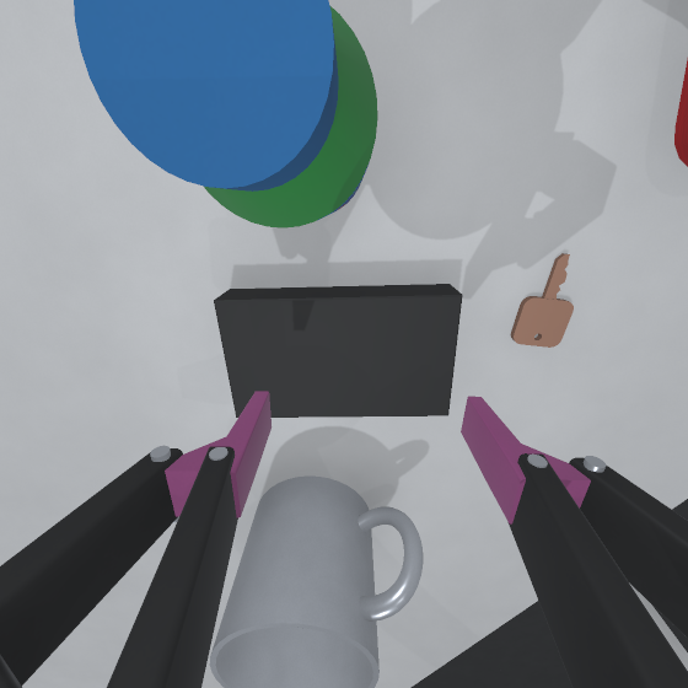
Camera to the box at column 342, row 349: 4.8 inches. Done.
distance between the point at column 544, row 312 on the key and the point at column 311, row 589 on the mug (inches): 5.4
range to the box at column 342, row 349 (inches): 4.8
